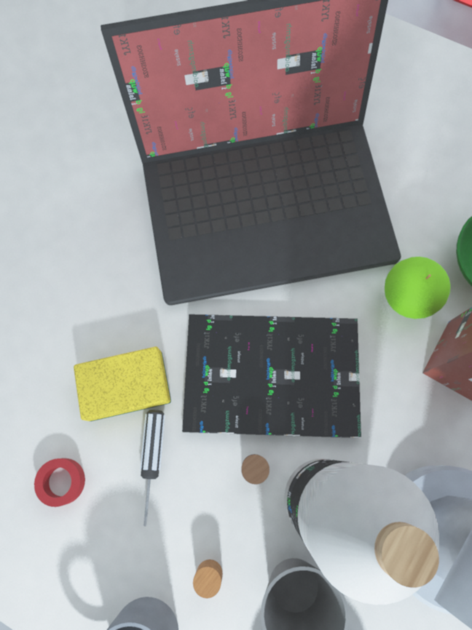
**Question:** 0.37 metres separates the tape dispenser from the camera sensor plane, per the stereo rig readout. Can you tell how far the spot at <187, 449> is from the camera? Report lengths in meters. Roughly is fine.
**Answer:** Approximately 0.58 metres.

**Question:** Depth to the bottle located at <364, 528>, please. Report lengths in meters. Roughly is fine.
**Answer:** It's 0.3 metres away.

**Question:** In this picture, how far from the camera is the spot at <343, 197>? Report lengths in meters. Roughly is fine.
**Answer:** Somewhere near 0.65 metres.

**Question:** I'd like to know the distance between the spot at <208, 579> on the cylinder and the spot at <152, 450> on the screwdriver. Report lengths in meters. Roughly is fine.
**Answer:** Straight line: 0.14 metres.

